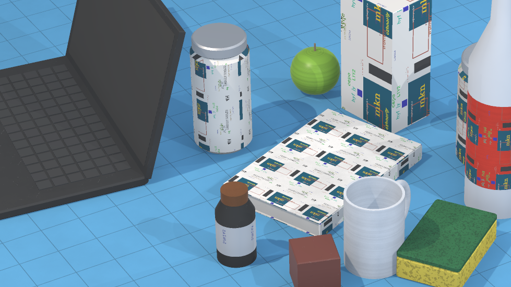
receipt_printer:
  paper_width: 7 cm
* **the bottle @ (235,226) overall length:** 10 cm
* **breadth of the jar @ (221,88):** 7 cm
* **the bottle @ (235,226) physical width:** 4 cm
